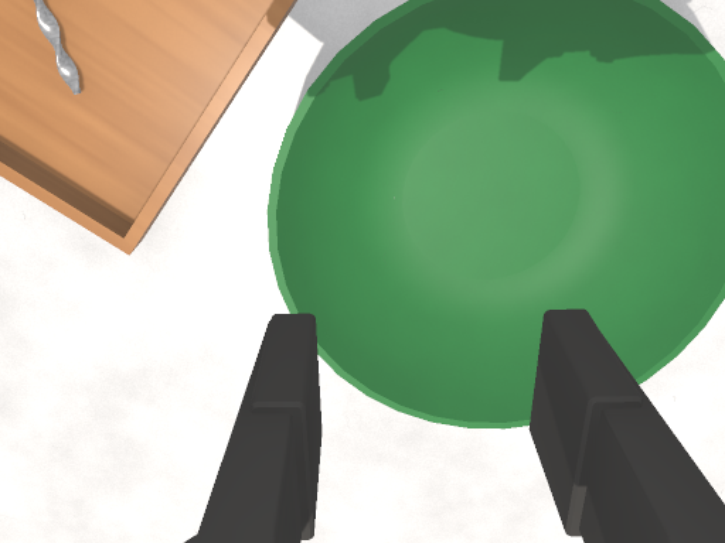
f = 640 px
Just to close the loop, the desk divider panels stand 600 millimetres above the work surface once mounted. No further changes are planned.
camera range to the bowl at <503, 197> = 251 millimetres
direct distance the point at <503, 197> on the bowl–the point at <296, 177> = 83 millimetres
